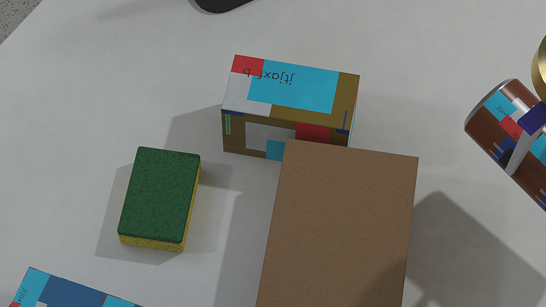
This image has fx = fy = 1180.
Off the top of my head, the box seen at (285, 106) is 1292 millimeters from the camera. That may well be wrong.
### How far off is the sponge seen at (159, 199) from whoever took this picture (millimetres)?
About 1117 millimeters

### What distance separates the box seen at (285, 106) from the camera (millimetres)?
About 1105 millimeters

